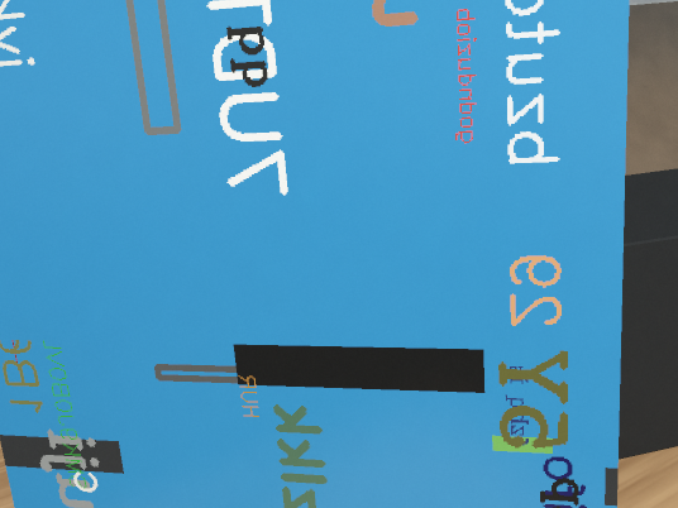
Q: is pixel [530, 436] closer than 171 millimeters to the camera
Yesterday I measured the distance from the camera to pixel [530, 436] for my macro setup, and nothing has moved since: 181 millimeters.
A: Nope
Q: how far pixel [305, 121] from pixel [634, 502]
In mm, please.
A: Approx. 203 millimeters
